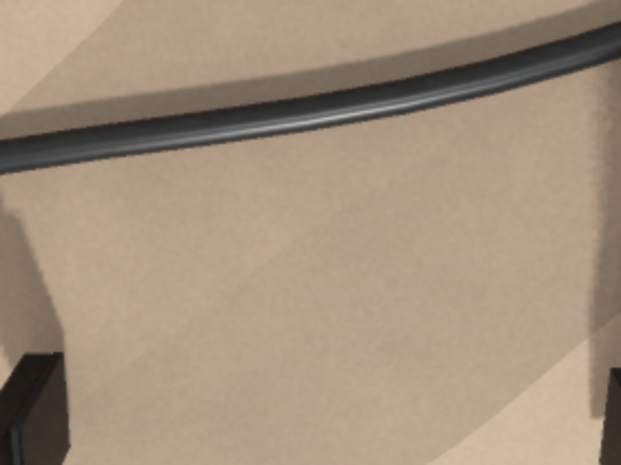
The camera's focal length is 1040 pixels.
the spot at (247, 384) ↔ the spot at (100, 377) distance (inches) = 0.7
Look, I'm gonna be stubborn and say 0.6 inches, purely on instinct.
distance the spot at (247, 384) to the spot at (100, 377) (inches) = 0.7
